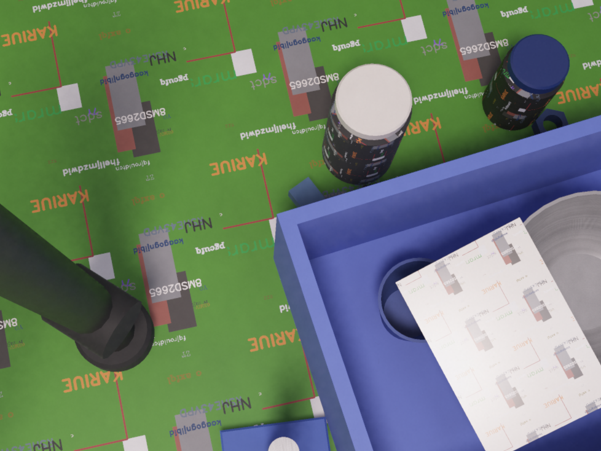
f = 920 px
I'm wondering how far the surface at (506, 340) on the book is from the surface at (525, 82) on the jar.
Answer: 258 millimeters
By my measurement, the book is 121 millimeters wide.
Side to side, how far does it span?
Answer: 121 millimeters
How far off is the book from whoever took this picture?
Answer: 801 millimeters
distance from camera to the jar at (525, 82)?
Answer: 883 millimeters
